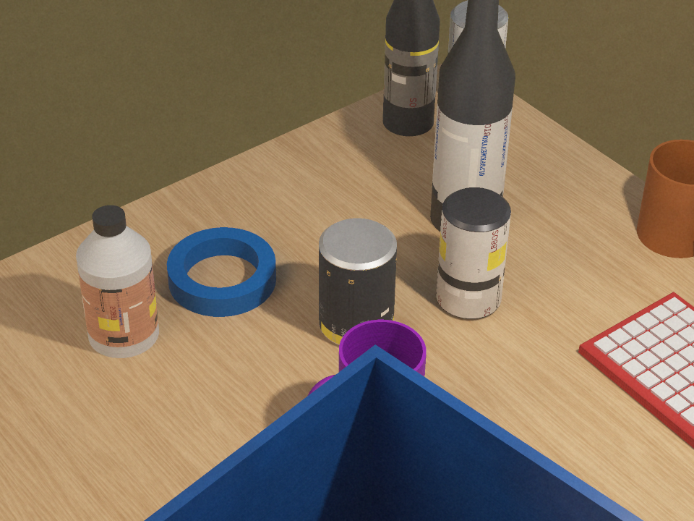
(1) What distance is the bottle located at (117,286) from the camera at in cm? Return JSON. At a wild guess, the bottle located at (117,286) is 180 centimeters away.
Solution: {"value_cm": 133}
